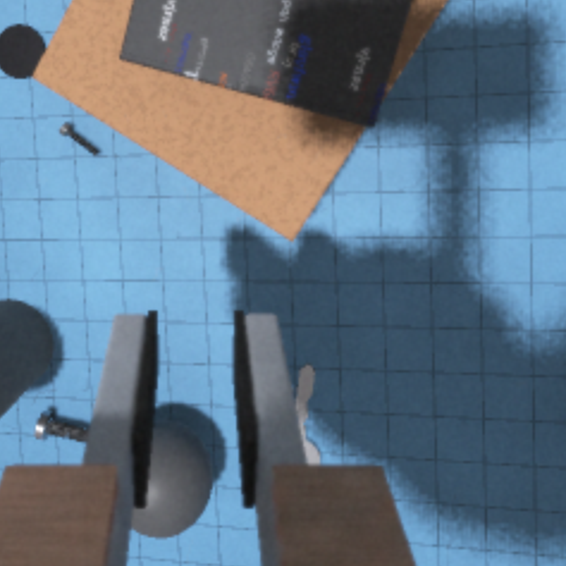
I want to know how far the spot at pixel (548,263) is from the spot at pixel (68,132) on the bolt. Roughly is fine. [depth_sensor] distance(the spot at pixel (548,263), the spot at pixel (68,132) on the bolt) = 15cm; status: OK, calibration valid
15cm.
